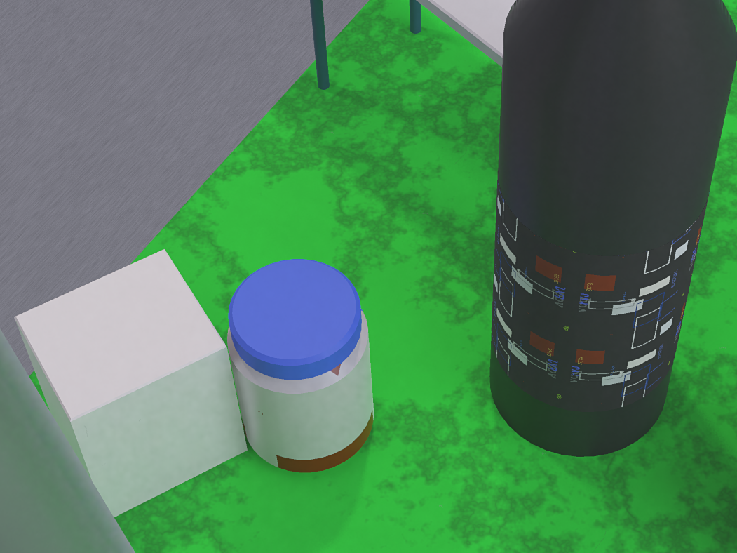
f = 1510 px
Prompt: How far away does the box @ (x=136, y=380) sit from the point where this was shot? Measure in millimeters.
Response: 655mm.

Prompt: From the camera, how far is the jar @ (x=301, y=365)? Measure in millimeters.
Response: 652mm.

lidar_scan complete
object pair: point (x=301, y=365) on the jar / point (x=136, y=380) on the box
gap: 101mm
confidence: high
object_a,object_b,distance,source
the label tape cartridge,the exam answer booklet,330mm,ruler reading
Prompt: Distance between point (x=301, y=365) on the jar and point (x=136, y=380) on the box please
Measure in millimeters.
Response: 101mm.

